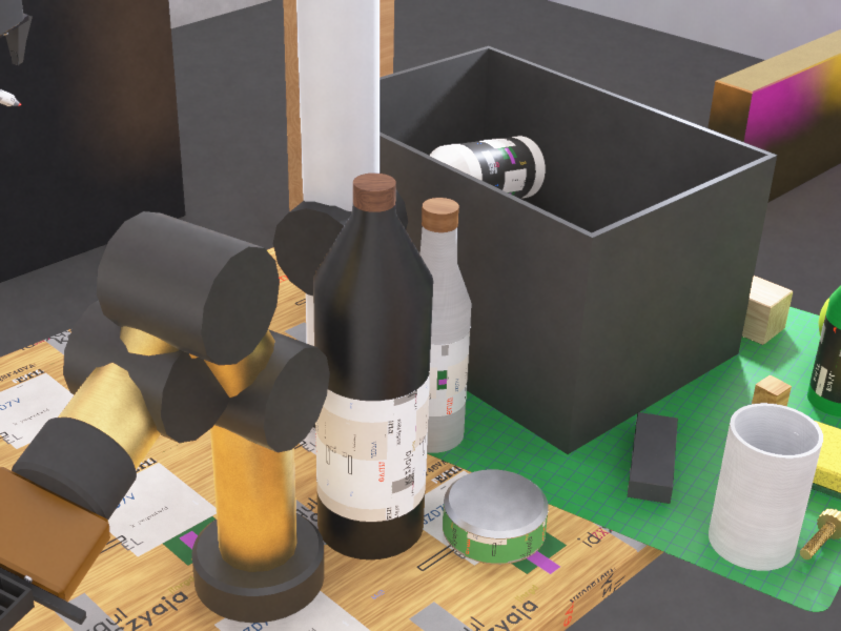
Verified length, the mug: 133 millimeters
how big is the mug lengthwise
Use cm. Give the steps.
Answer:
Physical span ≈ 13.3 cm (from the question)
So the length is 13.3 cm.
